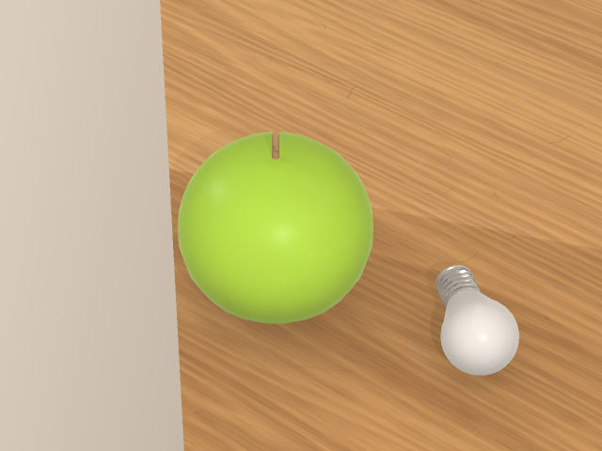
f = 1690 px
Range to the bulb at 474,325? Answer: 571 mm
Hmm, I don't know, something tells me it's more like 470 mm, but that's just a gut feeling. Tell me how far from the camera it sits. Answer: 571 mm
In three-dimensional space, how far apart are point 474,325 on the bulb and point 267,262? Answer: 73 mm
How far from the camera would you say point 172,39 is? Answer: 742 mm
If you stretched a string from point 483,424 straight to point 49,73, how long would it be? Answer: 266 mm
